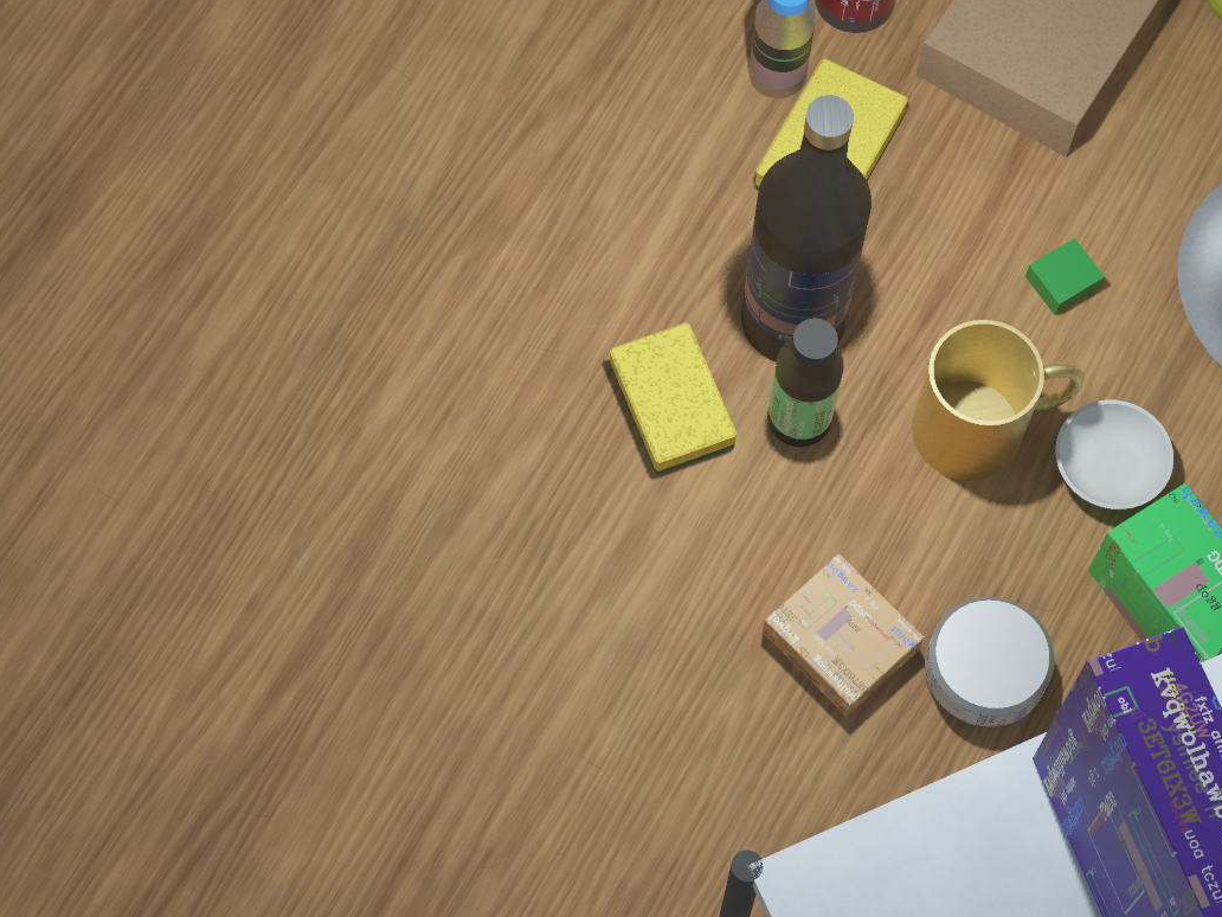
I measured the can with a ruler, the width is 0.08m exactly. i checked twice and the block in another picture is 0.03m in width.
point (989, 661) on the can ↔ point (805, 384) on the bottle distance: 0.21m.
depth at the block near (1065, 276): 1.95m.
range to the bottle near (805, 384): 1.83m.
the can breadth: 0.08m.
